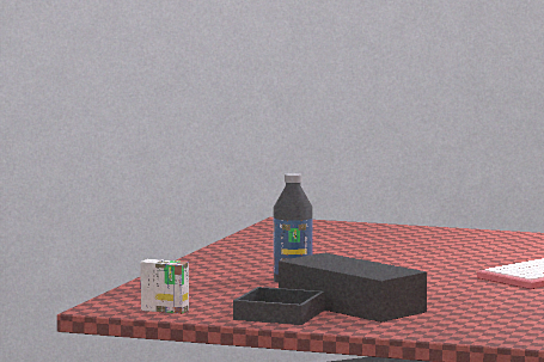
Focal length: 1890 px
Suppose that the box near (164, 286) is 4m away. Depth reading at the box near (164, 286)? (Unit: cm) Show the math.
Distance from the camera ≈ 400.0 cm (from the question)
So the depth is 400.0 cm.
